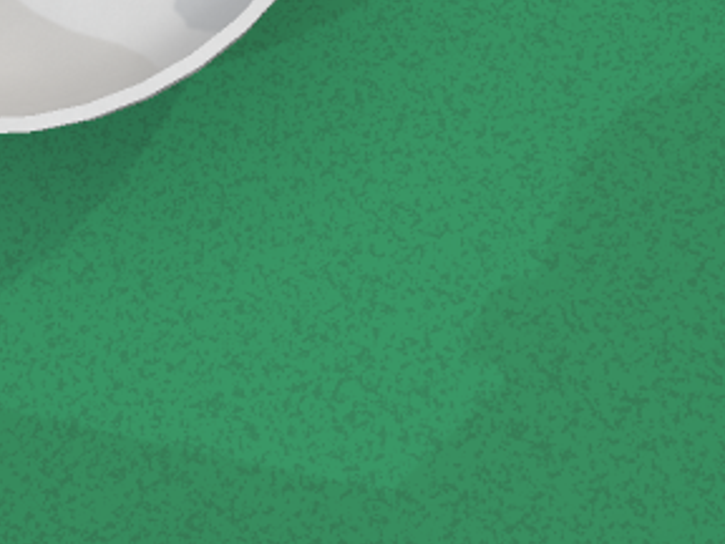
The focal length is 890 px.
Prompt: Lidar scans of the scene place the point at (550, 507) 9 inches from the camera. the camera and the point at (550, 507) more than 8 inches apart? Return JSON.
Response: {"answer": true}

